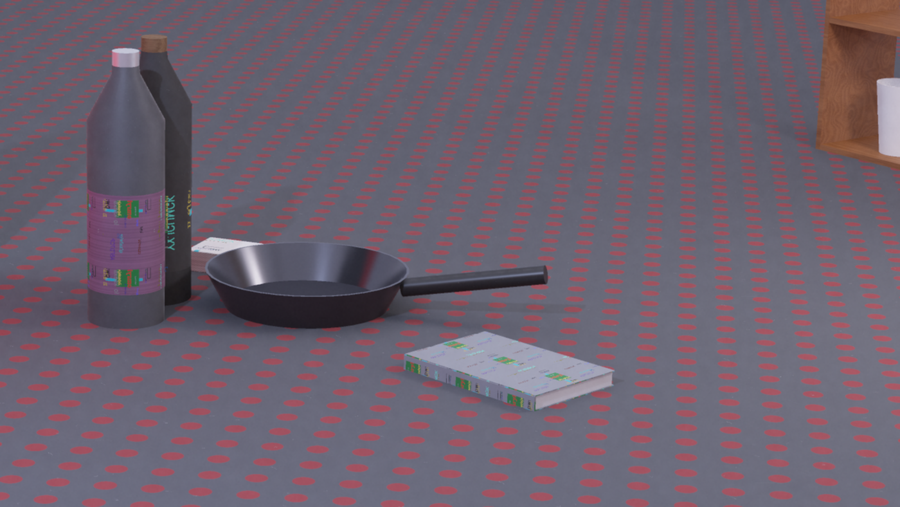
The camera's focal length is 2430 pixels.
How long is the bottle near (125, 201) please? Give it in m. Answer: 0.32 metres
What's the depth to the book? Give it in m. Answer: 2.59 metres
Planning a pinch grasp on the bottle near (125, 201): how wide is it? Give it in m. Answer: 0.09 metres
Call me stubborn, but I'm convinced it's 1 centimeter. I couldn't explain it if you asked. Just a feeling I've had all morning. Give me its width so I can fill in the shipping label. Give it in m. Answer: 0.09 metres
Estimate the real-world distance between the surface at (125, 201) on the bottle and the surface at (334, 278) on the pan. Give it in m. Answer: 0.34 metres
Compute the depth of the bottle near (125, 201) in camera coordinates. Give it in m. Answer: 2.71 metres
